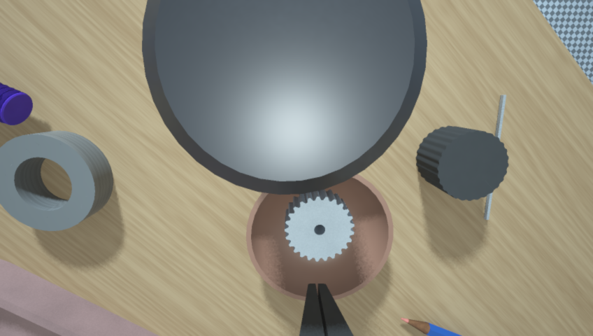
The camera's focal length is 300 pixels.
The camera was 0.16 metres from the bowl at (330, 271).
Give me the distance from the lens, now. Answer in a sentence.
I'll go with the given 0.16 metres.

